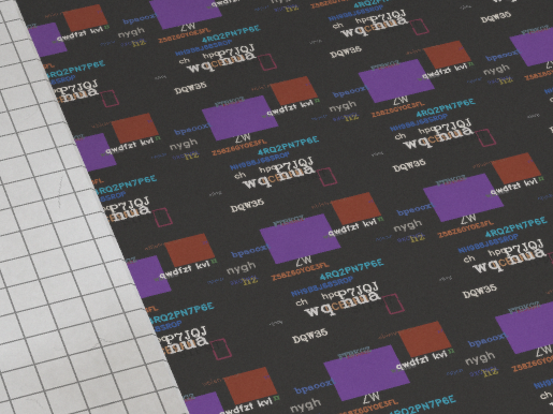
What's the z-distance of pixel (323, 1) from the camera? 2.13 m
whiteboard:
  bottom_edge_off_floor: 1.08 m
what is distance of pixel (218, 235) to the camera 1.92 m
